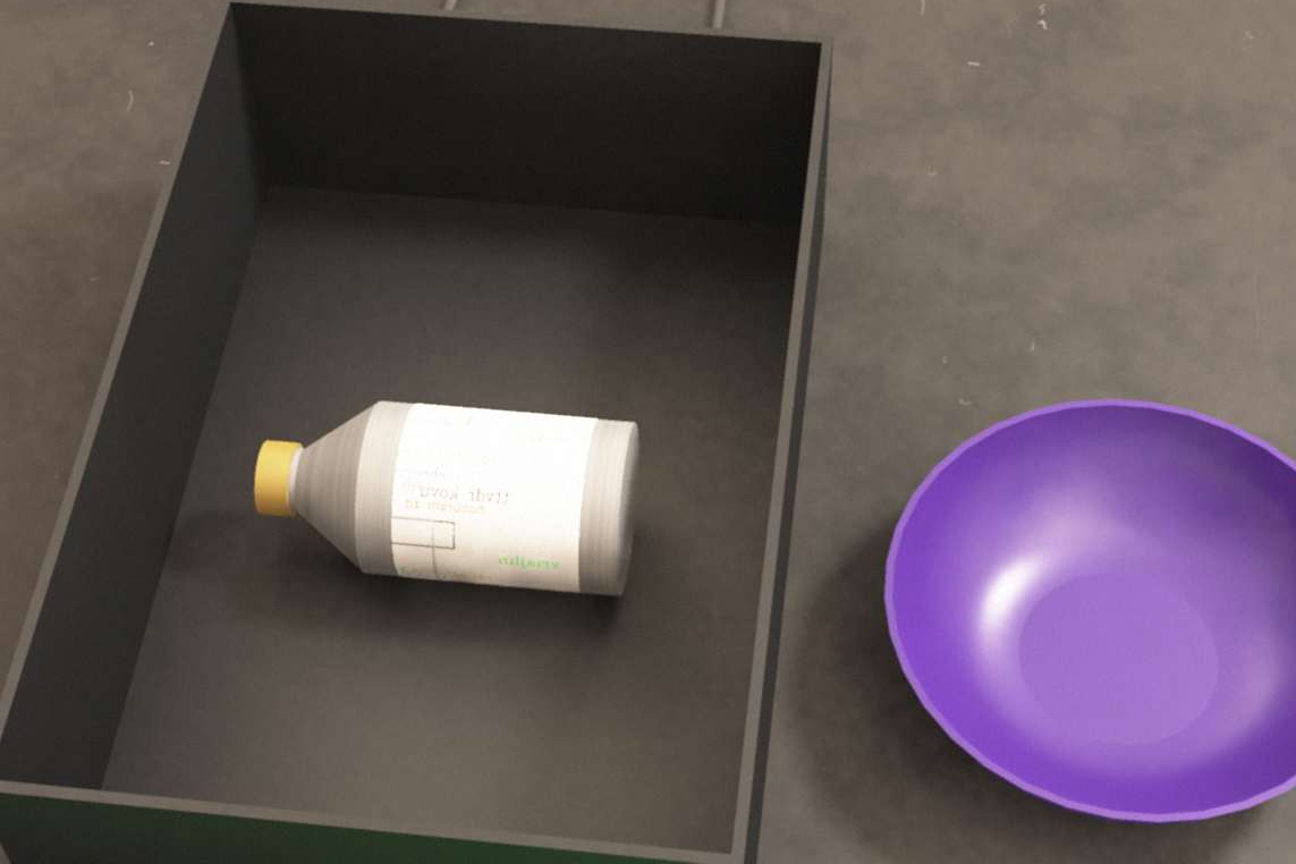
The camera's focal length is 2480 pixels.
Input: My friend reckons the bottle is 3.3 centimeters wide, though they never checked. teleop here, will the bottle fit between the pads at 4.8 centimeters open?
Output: no
